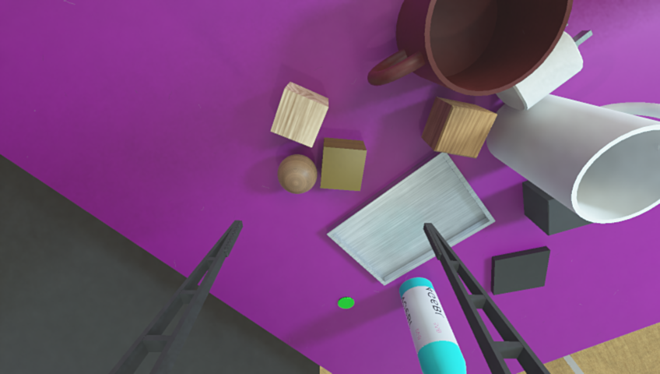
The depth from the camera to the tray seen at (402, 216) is 31.9 cm.
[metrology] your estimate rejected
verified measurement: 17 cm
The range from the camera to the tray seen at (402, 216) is 17 cm.
